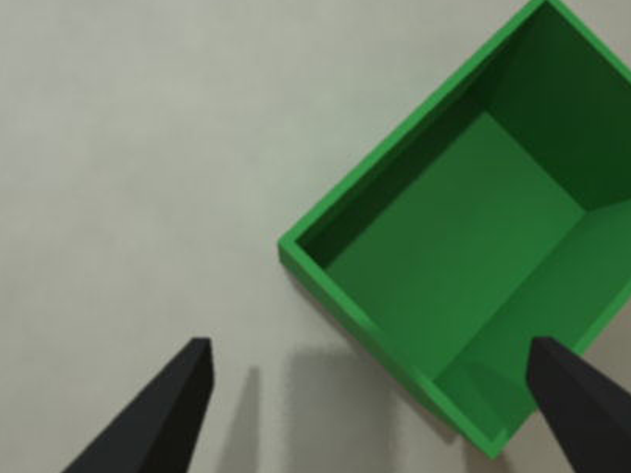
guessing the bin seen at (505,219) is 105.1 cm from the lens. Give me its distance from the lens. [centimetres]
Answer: 19.8 cm
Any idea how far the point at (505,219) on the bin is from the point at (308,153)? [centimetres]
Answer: 8.9 cm
